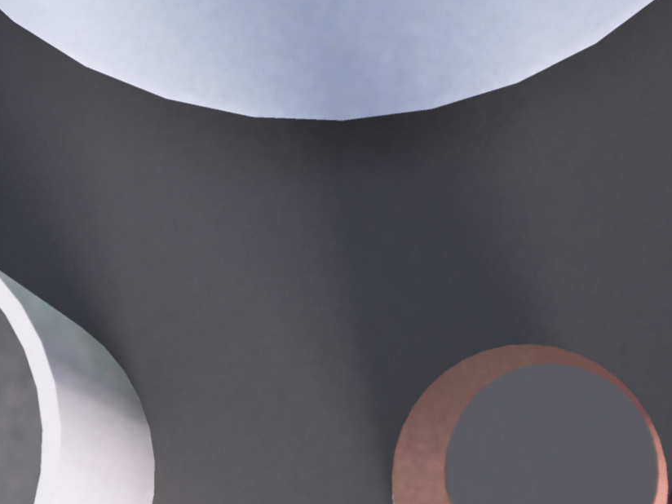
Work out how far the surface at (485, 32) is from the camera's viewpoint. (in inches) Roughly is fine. 13
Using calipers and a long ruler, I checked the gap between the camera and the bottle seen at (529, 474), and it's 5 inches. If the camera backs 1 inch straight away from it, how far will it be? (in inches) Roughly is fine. 6
